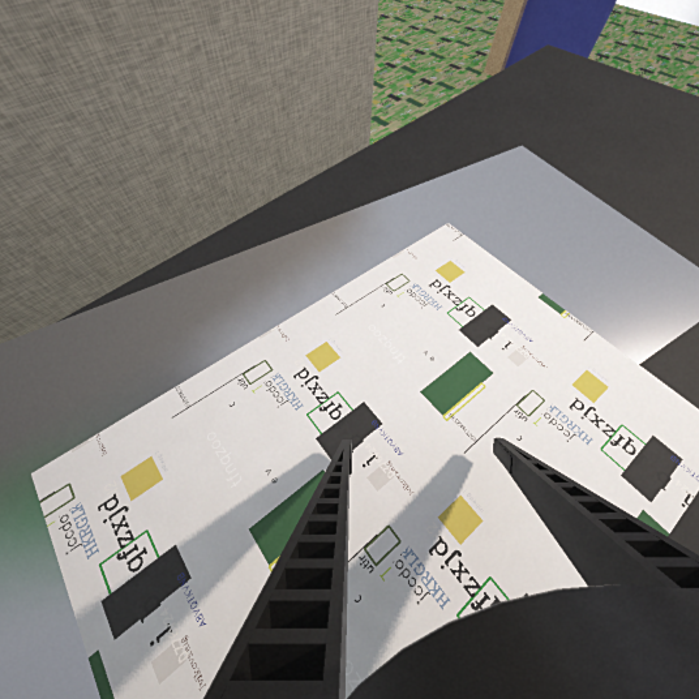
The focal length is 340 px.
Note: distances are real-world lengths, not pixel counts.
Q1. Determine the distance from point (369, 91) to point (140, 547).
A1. 31.5 in

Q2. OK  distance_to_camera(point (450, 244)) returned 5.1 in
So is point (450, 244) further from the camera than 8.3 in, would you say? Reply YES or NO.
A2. NO

